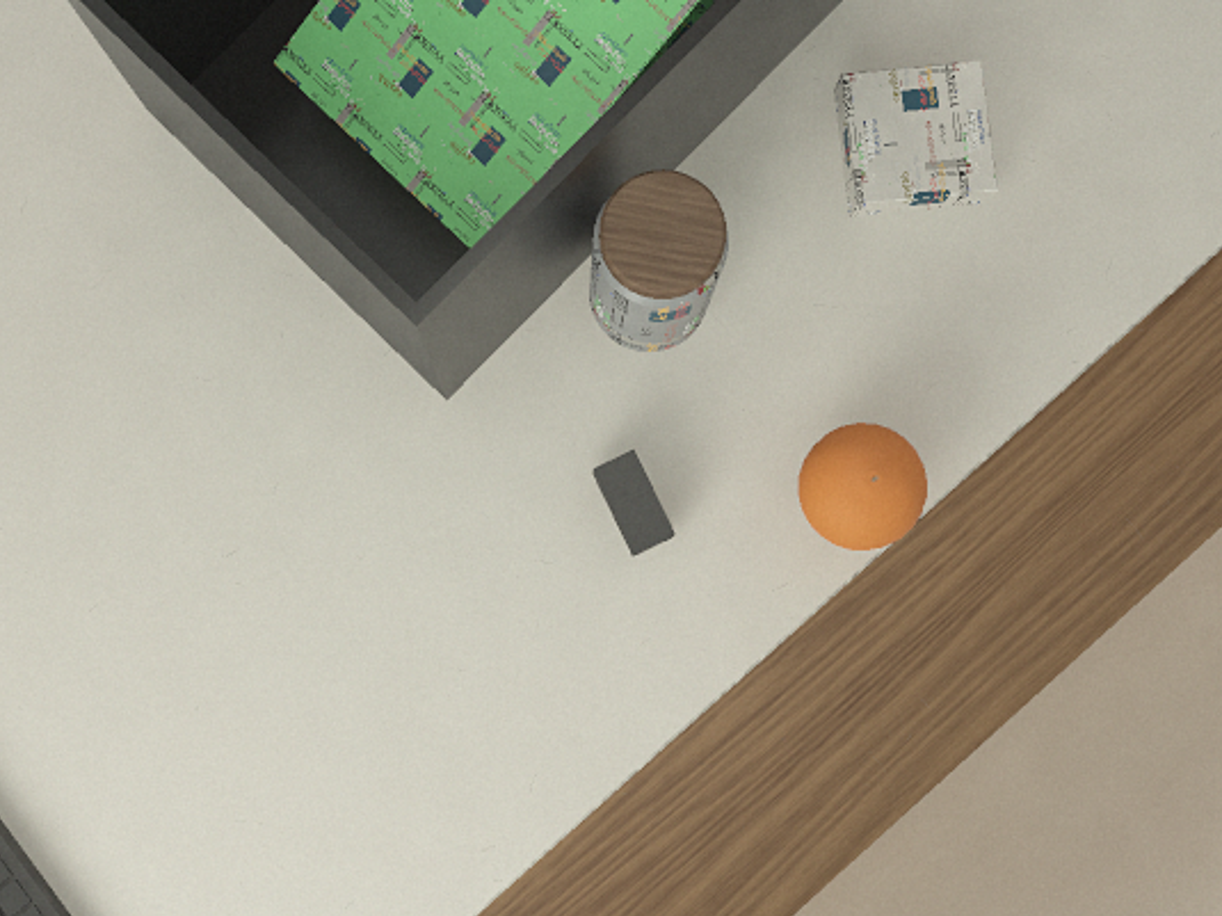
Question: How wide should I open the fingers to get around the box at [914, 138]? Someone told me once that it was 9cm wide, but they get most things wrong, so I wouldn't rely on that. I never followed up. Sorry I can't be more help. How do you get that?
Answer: Depth: about 102.6 cm
Edges: (842, 146), (989, 130)
Size in pixels = sqrt((989 - 842)^2 + (146 - 130)^2) = 148 px
Focal length: about 1700 px
Real size = depth * size in pixels / focal length = 102.6 * 148 / 1700 = 8.9 cm
